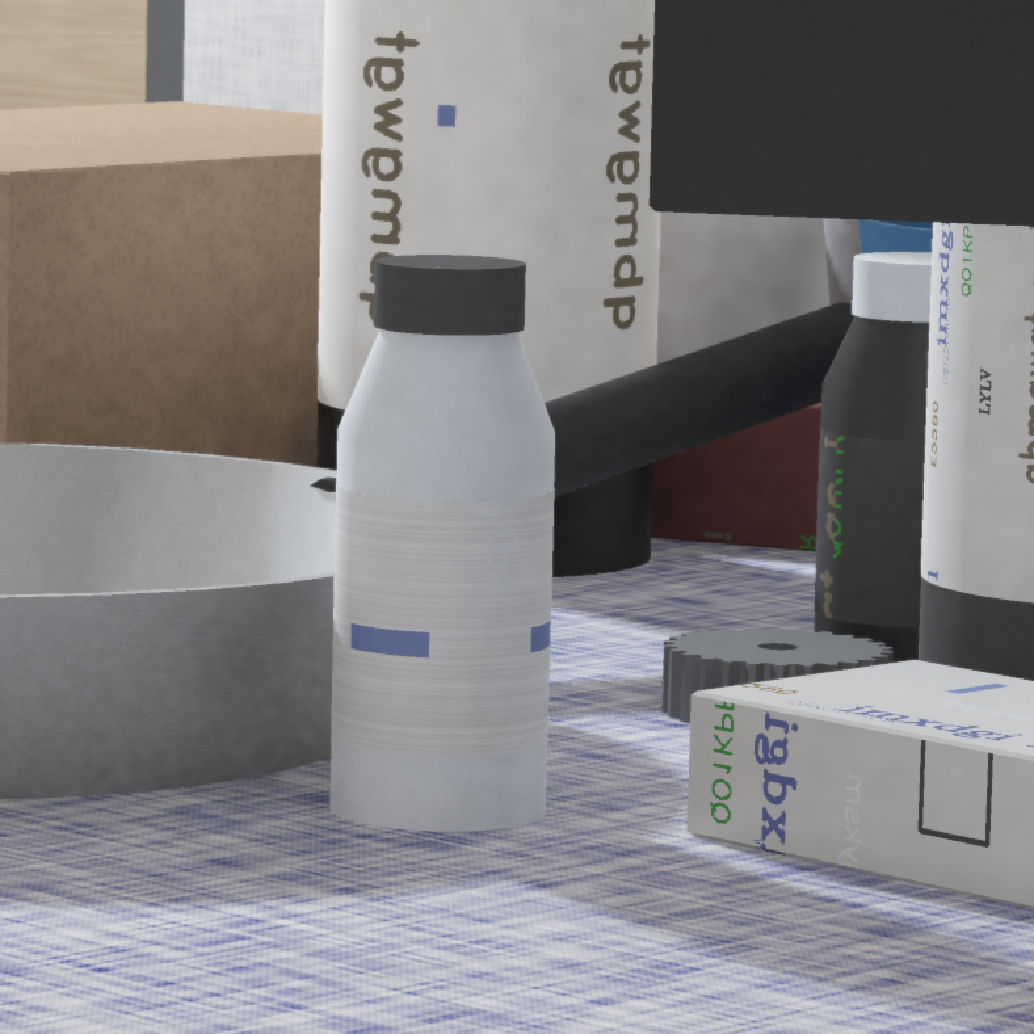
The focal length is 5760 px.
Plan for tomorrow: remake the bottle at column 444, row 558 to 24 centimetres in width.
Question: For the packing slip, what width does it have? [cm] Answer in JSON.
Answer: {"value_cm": 4.3}

